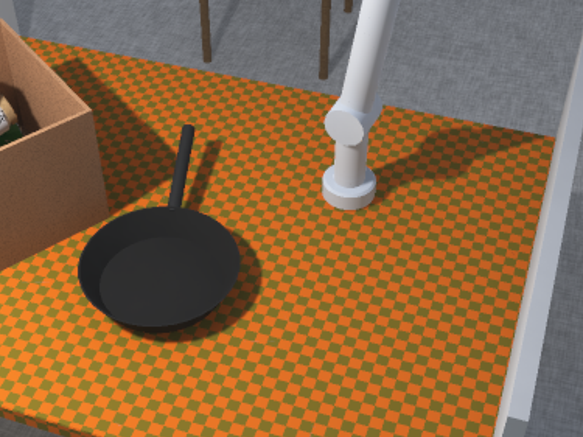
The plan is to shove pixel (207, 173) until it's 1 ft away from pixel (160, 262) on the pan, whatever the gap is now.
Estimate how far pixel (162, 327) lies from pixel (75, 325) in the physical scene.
Somewhere around 0.5 ft.
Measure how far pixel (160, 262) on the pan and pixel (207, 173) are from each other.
About 0.7 ft apart.
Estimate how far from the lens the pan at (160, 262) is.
5 ft.
